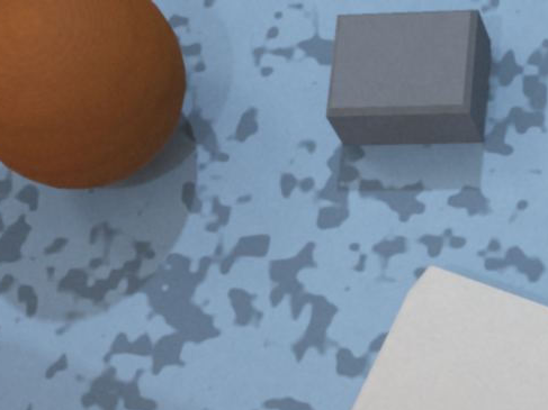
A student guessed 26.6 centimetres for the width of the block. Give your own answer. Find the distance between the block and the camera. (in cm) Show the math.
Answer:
Real size ≈ 3.0 cm
Endpoints: (330, 79), (488, 75)
Size in the image = sqrt((488 - 330)^2 + (79 - 75)^2) = 158 px
Focal length ≈ 1780 px
Distance = focal length * real size / size in the image = 1780 * 3.0 / 158 = 33.8 cm
